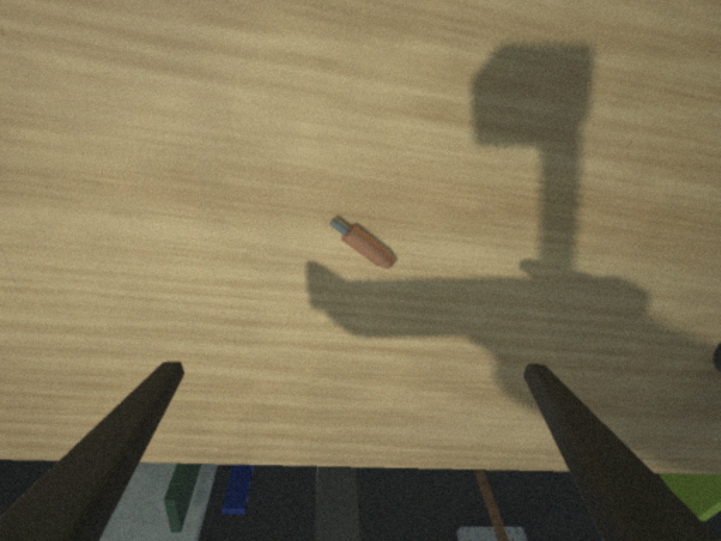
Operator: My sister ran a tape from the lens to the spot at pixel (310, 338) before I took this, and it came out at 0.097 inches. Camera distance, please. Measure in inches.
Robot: I think there's been a mix-up: it looks like 9.4 inches, not 0.097 inches.
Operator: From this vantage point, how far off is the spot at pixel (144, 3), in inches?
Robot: About 5.5 inches.
